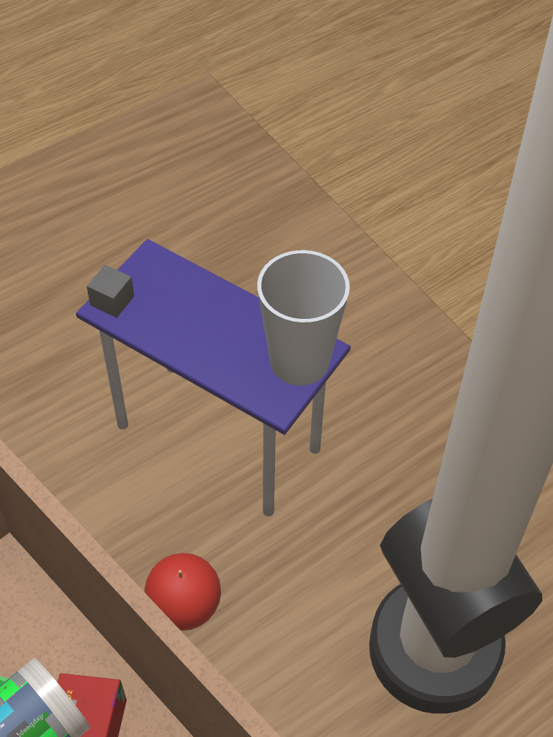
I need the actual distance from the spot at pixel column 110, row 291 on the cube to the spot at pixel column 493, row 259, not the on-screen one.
44.9 centimeters
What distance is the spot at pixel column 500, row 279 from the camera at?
54.9 centimeters
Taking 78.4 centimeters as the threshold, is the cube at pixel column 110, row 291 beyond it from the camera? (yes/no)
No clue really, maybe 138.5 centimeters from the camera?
yes
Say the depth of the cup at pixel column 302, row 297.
90.6 centimeters
